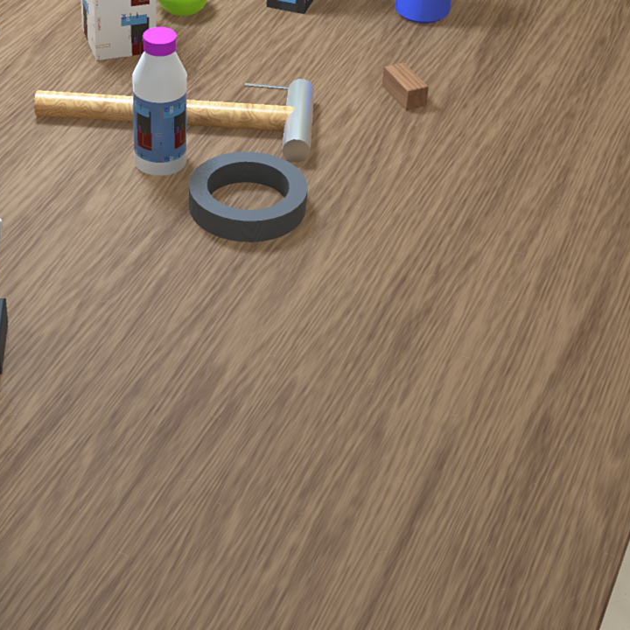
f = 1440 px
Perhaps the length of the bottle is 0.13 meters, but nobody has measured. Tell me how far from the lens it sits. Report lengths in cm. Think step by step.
Physical size ≈ 14.3 cm
Edges: (160, 27), (160, 175)
Apparent size = 175 - 27 = 148 px
Distance from the camera = focal length * physical size / apparent size = 1440 * 14.3 / 148 = 139.1 cm
